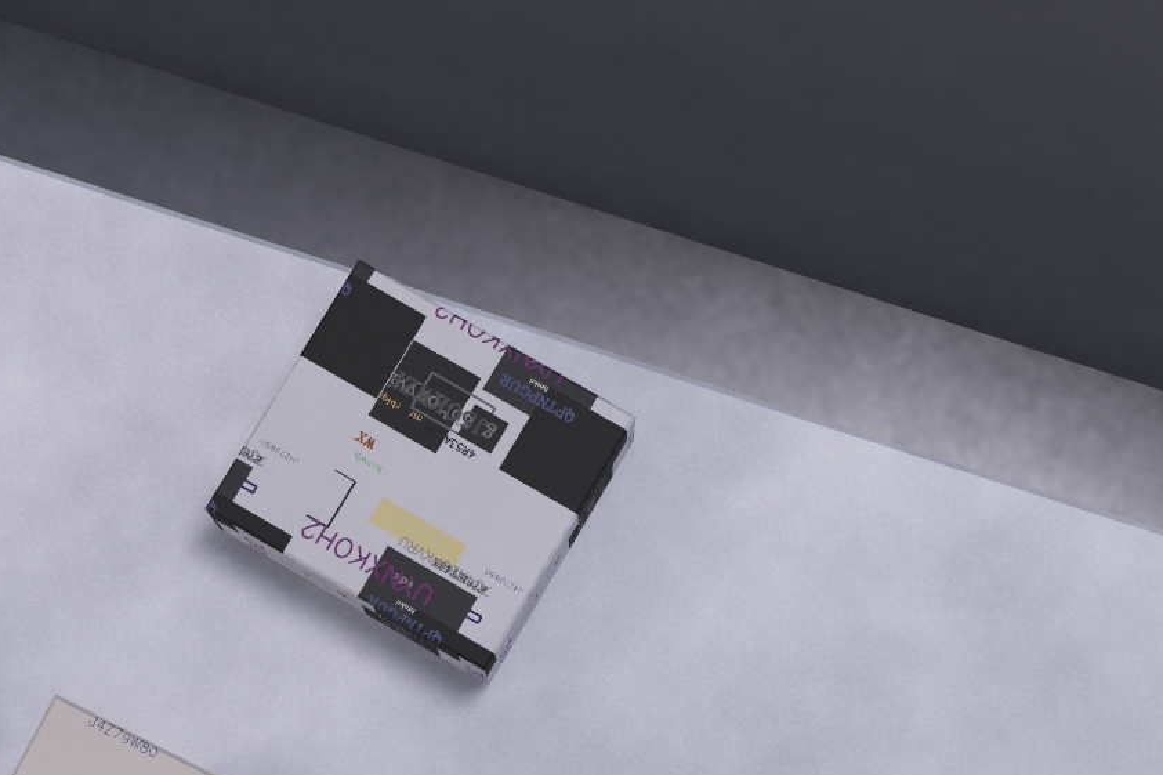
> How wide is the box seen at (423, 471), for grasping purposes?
About 8.1 cm.
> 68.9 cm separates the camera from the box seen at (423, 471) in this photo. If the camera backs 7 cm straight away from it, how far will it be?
That would be 75.9 cm.
